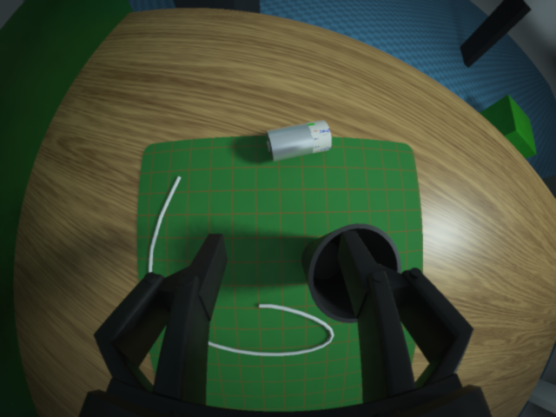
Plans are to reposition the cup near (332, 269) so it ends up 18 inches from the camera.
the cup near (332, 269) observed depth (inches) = 8.6
